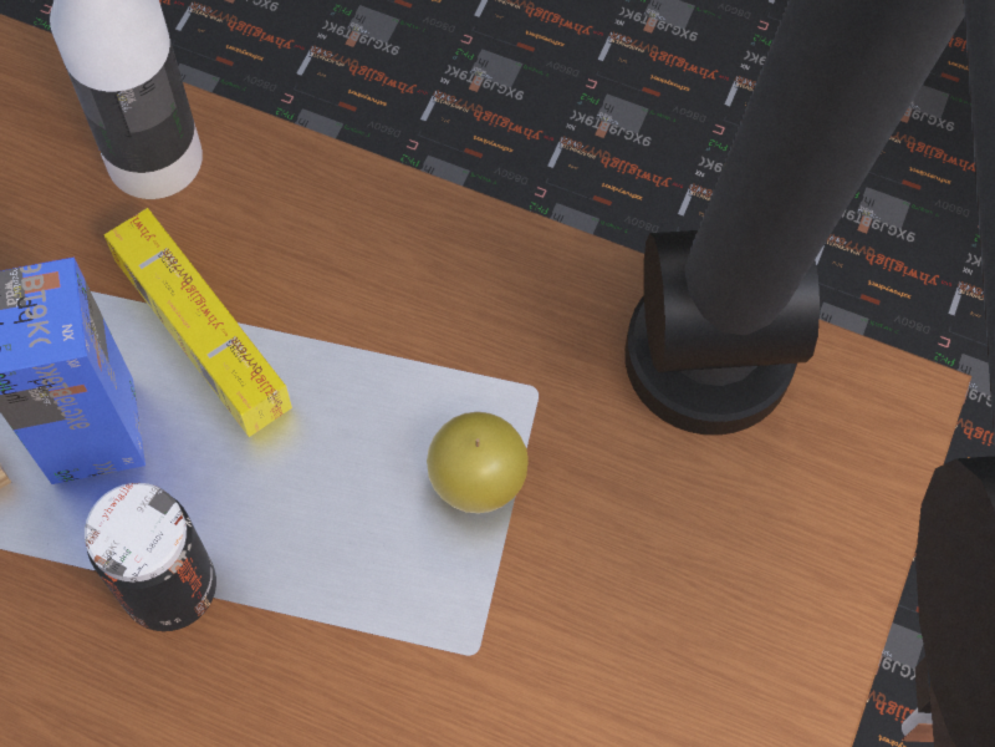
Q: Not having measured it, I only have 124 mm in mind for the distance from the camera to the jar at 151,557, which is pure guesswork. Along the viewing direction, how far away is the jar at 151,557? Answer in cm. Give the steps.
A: Physical size ≈ 6.4 cm
Endpoints: (106, 583), (194, 530)
Size in pixels = √((194 - 106)² + (583 - 530)²) = 103 px
Focal length ≈ 1590 px
Distance = focal length · physical size / size in pixels = 1590 · 6.4 / 103 = 98.8 cm
